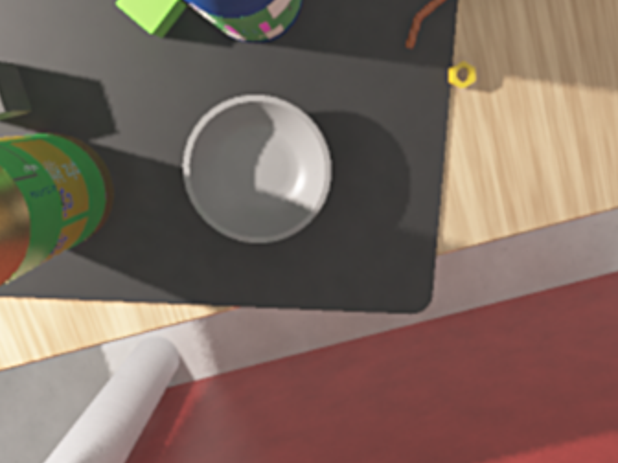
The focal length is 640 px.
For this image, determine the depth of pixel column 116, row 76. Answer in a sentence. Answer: The range from the camera to pixel column 116, row 76 is 36.8cm.
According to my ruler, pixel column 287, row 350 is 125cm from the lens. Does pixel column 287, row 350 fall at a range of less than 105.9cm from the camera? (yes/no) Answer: no
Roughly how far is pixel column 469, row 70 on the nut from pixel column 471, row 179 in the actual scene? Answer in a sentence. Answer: Measured in 3D, the distance from pixel column 469, row 70 on the nut to pixel column 471, row 179 is 6.2cm.
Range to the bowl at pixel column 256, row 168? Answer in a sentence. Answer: The camera sees the bowl at pixel column 256, row 168 at a depth of 37.2cm.
